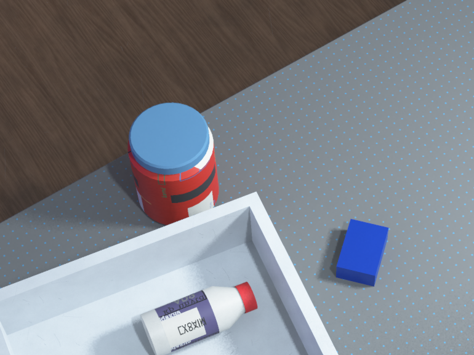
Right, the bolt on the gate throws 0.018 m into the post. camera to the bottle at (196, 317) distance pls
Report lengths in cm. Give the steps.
Actual size ≈ 11.6 cm
Edge pixels: (147, 336), (253, 294)
Size in pixels = √((253 - 147)² + (336 - 294)²) = 114 px
Focal length ≈ 1270 px
Depth = focal length × actual size / size in pixels = 1270 × 11.6 / 114 = 129.2 cm
